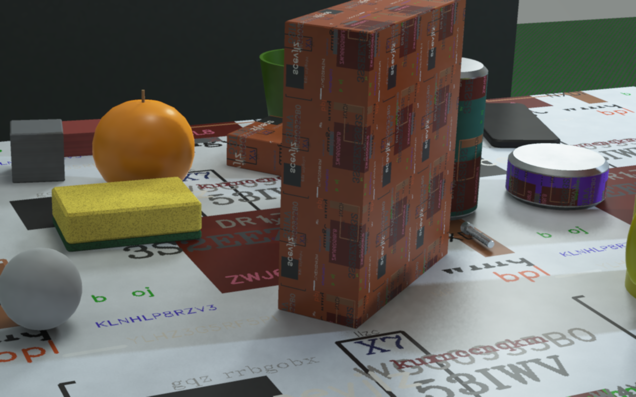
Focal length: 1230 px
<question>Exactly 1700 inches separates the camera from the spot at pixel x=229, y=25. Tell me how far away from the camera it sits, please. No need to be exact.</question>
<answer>Roughly 59 inches. The 1700 inches figure must have the wrong number or unit.</answer>
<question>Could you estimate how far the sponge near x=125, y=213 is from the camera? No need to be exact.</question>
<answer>36 inches.</answer>
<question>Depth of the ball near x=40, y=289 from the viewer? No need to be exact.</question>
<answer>29 inches.</answer>
